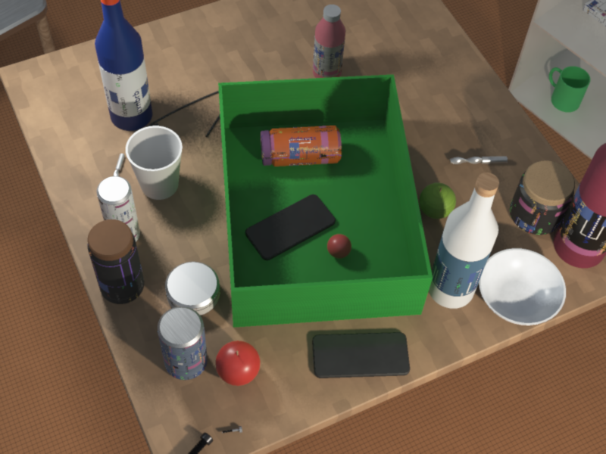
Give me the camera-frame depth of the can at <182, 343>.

About 1.35 m.

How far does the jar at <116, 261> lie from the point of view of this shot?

About 1.4 m.

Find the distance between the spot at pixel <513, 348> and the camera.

About 2.31 m.

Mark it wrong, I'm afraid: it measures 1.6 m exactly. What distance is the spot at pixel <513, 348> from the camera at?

1.6 m.

